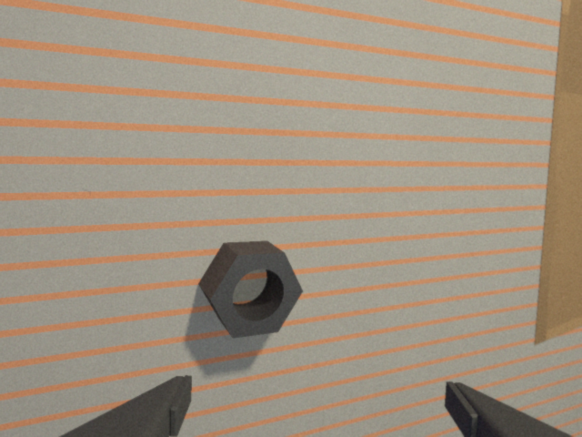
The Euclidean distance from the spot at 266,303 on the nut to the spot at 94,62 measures 12.7 cm.
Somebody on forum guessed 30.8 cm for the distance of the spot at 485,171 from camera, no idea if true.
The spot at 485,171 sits 28.5 cm from the camera.
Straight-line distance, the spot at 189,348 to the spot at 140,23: 14.4 cm.
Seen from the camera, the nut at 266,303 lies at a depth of 22.8 cm.
